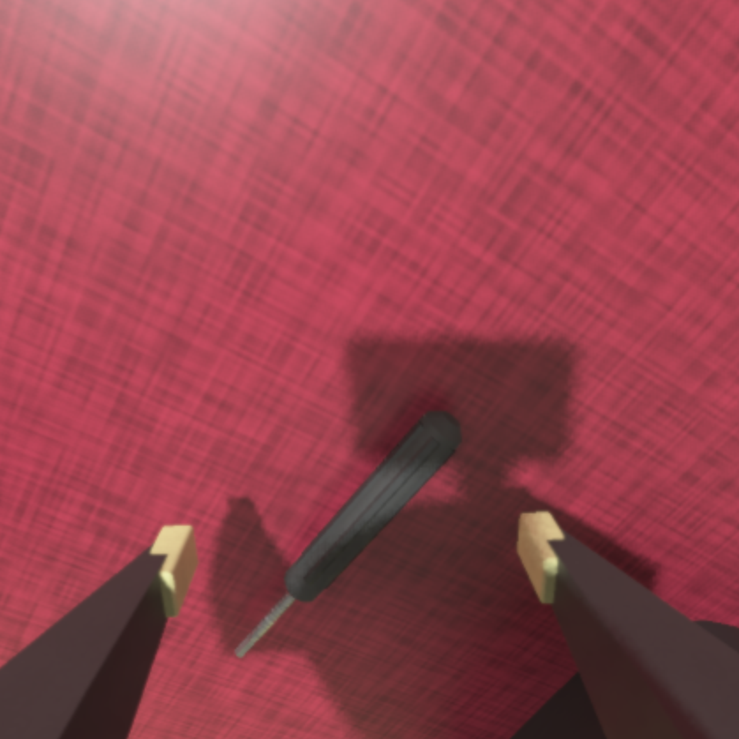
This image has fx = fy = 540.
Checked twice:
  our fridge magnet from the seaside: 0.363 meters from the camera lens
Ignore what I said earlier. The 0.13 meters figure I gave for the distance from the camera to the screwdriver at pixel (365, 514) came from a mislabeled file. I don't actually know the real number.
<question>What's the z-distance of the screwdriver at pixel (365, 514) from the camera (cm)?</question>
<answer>Around 14.2 cm</answer>
